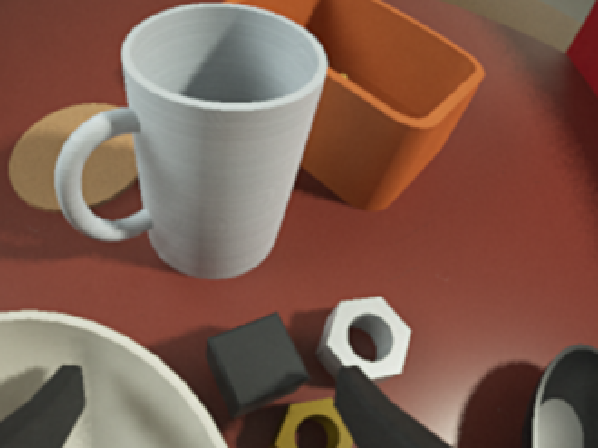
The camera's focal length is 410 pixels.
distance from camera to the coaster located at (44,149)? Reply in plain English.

0.226 m.

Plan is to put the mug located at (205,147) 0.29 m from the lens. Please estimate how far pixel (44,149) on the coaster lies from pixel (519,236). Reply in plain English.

Looks like 0.336 m.

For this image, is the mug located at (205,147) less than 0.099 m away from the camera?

No.

